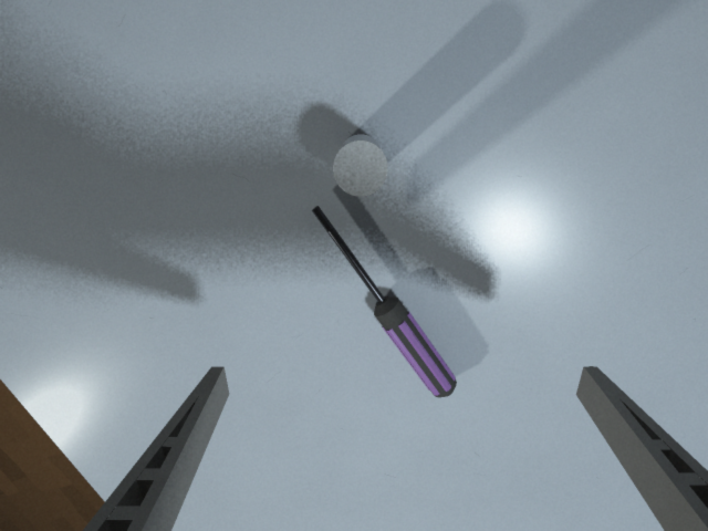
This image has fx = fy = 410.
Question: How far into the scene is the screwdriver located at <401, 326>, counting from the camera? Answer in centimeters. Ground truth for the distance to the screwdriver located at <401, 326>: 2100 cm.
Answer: About 15.8 cm, going by the photo. Is 2100 cm a typo?

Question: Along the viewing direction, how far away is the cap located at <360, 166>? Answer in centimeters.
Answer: It's 11.9 cm away.

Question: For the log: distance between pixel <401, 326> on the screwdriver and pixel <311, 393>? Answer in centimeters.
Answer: Straight line: 5.8 cm.

